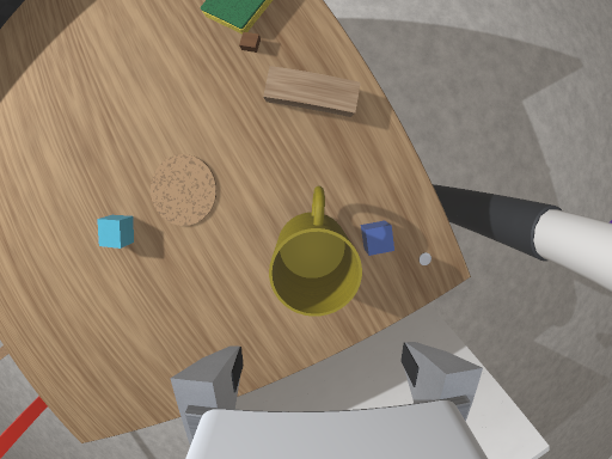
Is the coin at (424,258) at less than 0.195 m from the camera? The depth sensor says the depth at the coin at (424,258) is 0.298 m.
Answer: no
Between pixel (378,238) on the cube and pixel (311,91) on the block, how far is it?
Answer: 0.139 m
